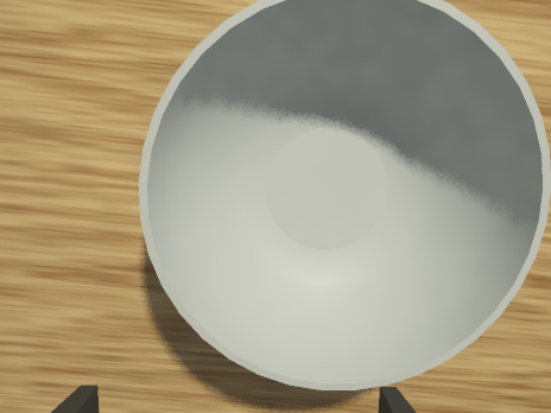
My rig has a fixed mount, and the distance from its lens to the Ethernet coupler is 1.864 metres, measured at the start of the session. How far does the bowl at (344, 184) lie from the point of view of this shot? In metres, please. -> 0.196
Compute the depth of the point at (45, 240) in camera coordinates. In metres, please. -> 0.202
